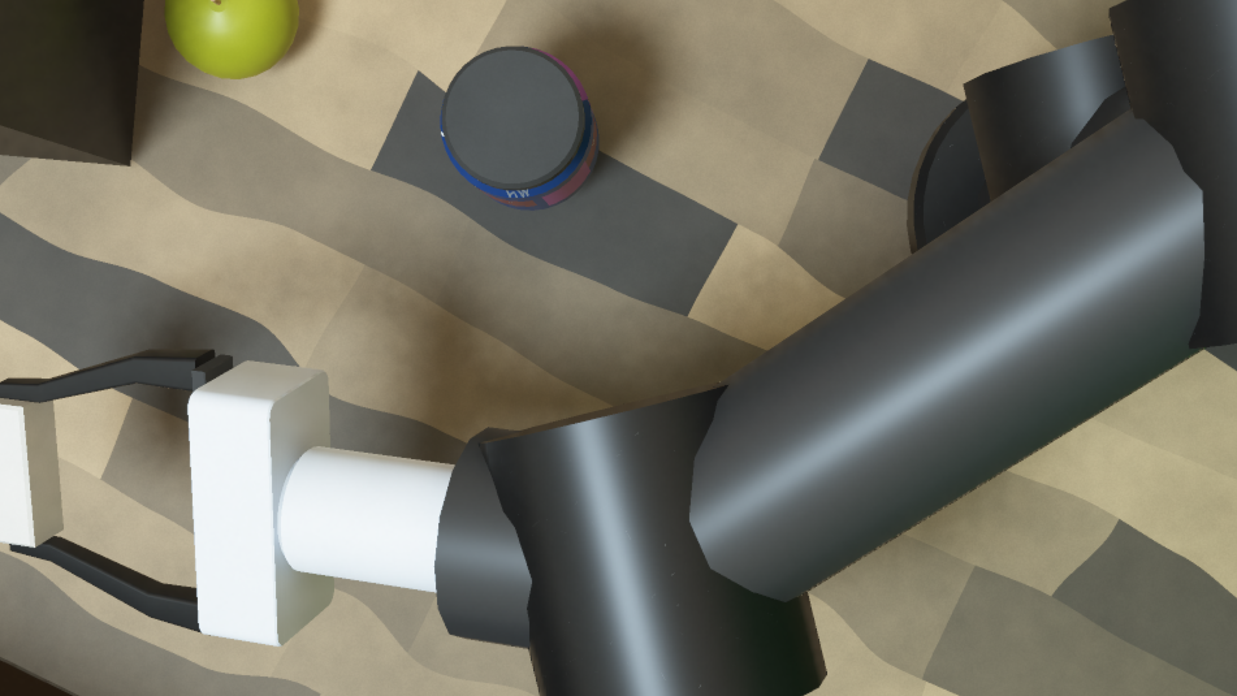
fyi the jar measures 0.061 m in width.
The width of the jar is 0.061 m.
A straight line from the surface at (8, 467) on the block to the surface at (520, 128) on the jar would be 0.241 m long.
